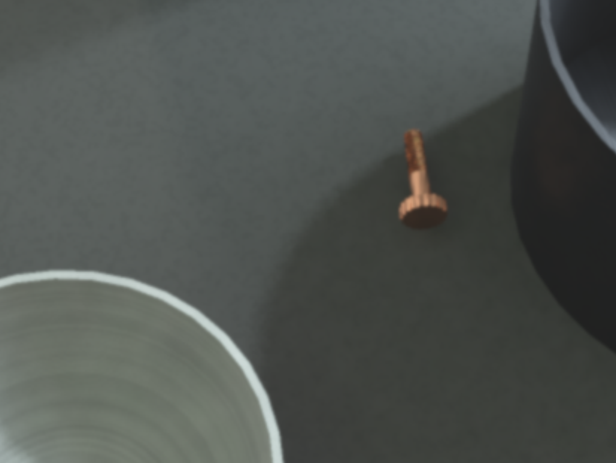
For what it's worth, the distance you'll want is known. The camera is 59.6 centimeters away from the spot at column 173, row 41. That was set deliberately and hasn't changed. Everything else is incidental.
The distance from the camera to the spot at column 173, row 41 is 59.6 centimeters.
